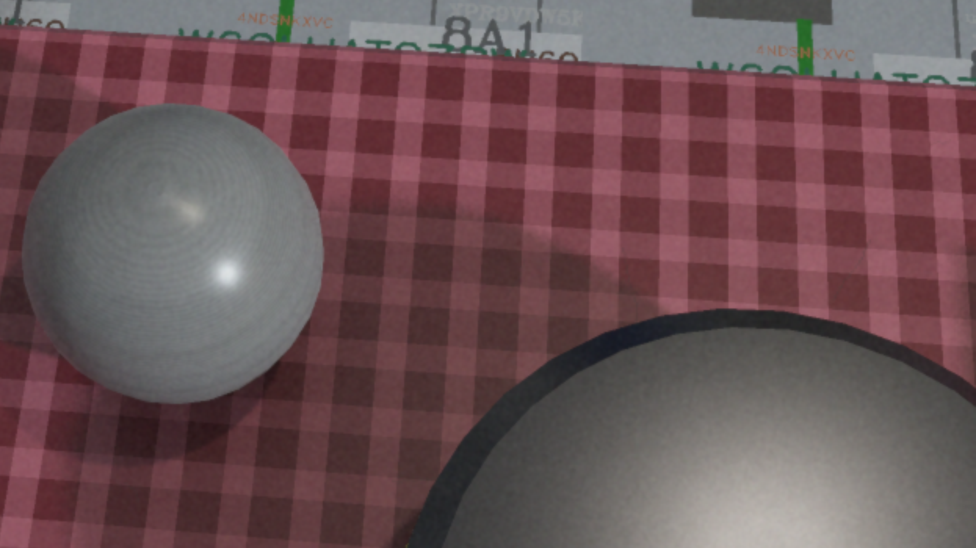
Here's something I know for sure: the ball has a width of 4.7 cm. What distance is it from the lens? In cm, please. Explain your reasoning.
Real size = 4.7 cm (from the question)
Opposite edges: (66, 359), (278, 147)
Size in pixels = √((278 - 66)² + (359 - 147)²) = 300 px
Focal length ≈ 1630 px
Depth = focal length × real size / size in pixels = 1630 × 4.7 / 300 = 25.5 cm
